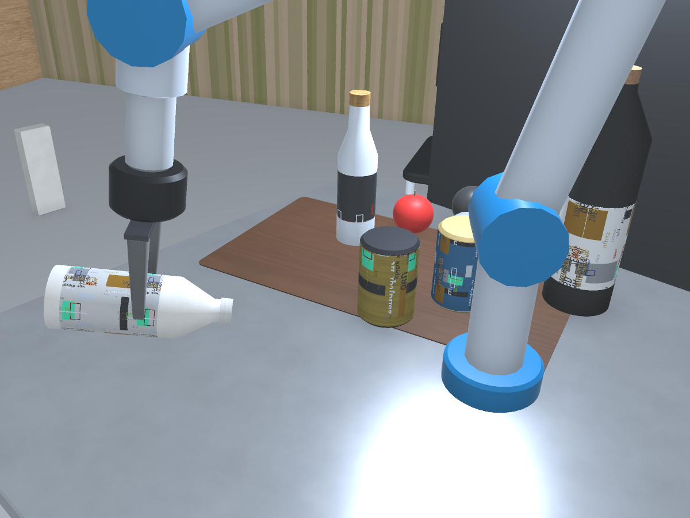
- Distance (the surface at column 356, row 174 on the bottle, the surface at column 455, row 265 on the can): 23 cm
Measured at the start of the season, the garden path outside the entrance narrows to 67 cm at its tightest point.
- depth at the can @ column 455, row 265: 82 cm
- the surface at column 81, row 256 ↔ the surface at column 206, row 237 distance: 161 cm
